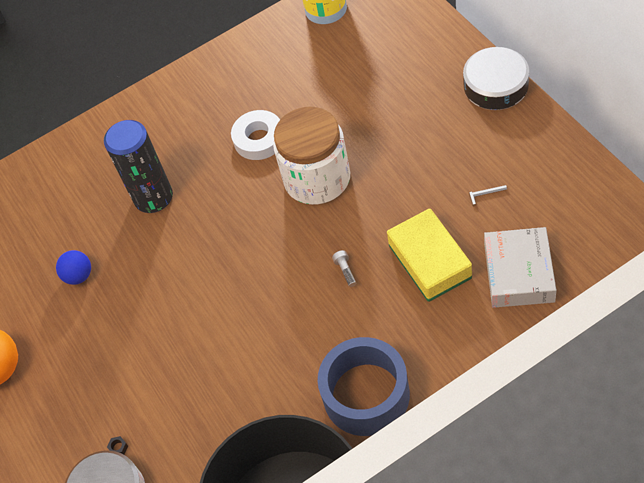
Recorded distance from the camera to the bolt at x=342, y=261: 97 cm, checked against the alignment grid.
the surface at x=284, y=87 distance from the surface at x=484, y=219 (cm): 26.5
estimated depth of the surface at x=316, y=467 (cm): 87.7
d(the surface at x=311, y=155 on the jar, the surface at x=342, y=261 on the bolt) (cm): 10.1
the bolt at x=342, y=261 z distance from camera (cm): 97
